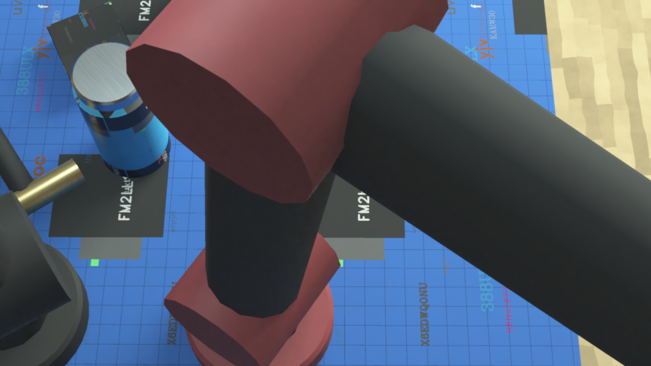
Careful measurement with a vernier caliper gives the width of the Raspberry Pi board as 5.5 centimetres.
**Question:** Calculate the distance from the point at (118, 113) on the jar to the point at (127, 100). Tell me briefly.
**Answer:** approx 1.8 centimetres

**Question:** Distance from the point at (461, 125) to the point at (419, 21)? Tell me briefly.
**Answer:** About 5.6 centimetres, straight-line.

